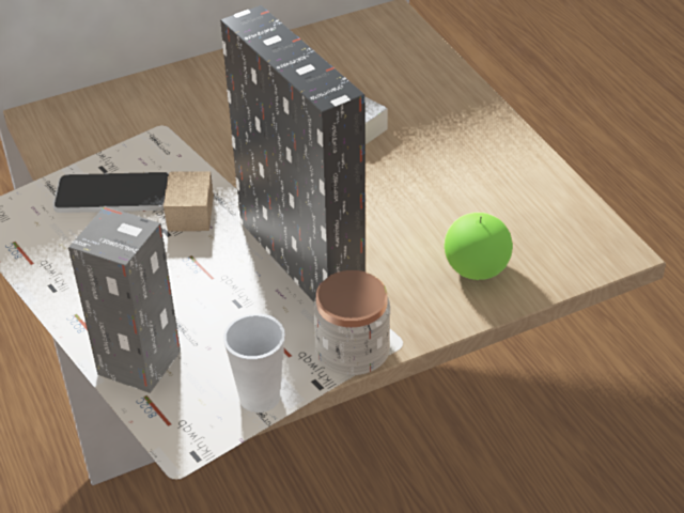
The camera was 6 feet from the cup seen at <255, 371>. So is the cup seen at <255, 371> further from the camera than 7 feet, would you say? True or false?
false
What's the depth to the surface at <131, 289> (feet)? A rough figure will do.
6 feet
